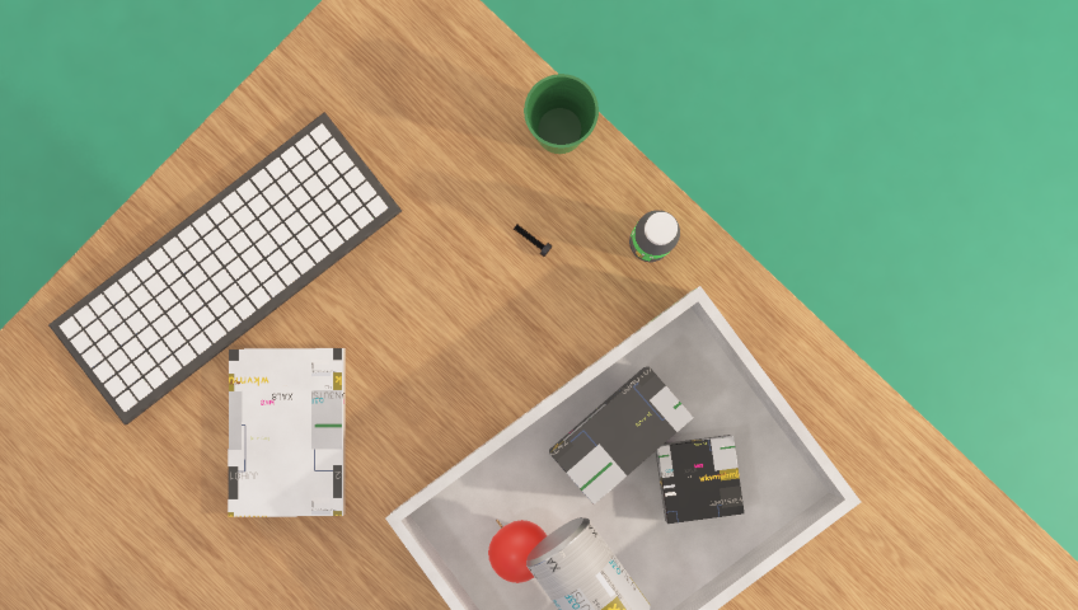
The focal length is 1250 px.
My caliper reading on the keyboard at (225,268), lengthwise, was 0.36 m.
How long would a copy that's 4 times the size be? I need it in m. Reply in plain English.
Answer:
Going by the figure you gave, it's 1.44 m.
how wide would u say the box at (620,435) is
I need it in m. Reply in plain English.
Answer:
0.07 m wide.
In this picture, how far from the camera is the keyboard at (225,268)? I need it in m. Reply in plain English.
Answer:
The camera is 1.29 m from the keyboard at (225,268).
